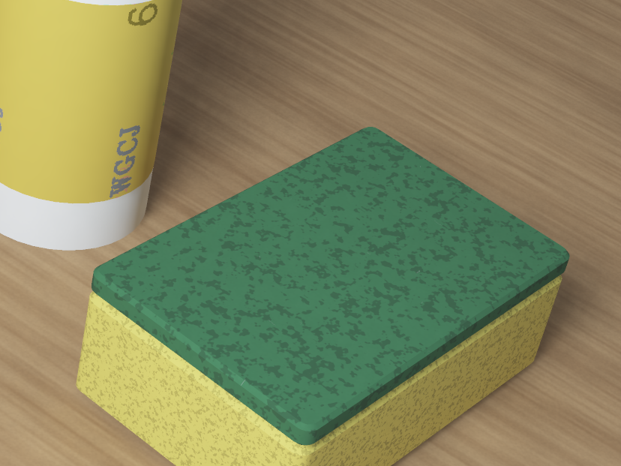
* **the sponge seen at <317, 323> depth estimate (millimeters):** 419
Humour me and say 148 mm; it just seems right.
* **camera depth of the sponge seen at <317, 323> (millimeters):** 419
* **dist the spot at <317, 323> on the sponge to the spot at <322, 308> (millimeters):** 6
